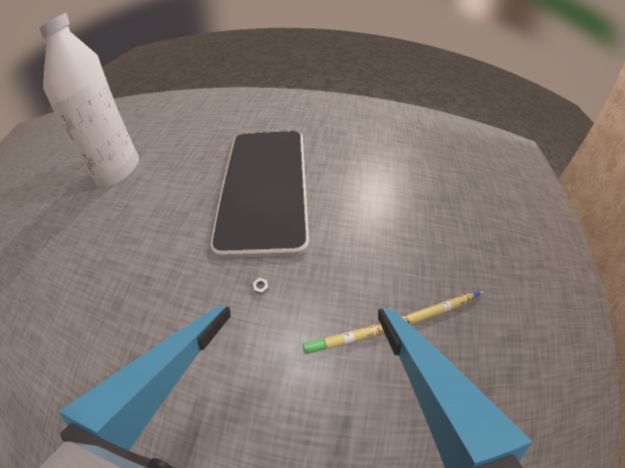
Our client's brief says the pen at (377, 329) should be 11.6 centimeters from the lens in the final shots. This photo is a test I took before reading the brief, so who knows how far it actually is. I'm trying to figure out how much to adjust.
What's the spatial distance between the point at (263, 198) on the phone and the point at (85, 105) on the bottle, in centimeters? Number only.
20.3
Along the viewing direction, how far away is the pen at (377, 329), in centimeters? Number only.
16.2
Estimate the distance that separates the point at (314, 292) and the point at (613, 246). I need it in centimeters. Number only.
46.3
